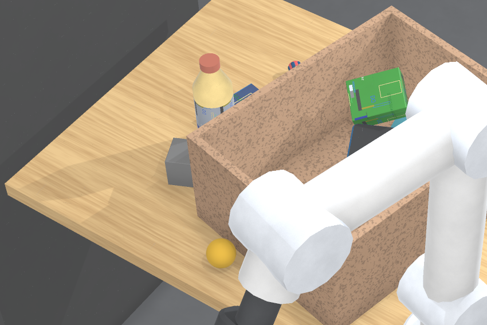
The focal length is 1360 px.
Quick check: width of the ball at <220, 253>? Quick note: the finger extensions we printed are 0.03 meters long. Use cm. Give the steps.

Depth ≈ 191.1 cm
Endpoints: (206, 253), (235, 253)
Span in pixels = 235 - 206 = 29 px
Physical span = depth * span in pixels / focal length = 191.1 * 29 / 1360 = 4.1 cm
